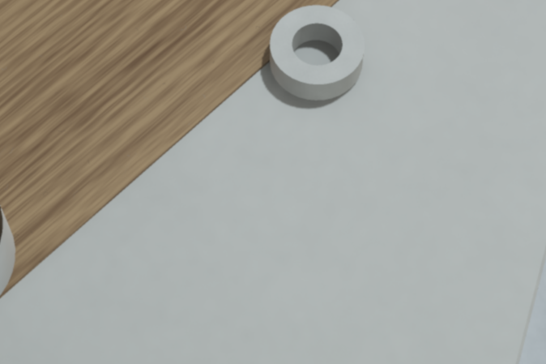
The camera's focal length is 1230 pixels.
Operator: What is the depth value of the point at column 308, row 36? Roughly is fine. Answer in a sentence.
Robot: The camera sees the point at column 308, row 36 at a depth of 80 centimetres.
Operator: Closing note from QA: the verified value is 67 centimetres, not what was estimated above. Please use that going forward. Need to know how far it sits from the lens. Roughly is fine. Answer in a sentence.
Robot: In camera coordinates, the point at column 308, row 36 has a depth of 67 centimetres.
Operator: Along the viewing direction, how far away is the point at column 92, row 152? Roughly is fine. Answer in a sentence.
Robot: The camera sees the point at column 92, row 152 at a depth of 64 centimetres.
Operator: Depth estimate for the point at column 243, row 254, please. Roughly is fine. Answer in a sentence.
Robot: The range from the camera to the point at column 243, row 254 is 62 centimetres.
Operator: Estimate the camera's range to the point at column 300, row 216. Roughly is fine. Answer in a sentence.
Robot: The z-distance from the camera to the point at column 300, row 216 is 63 centimetres.
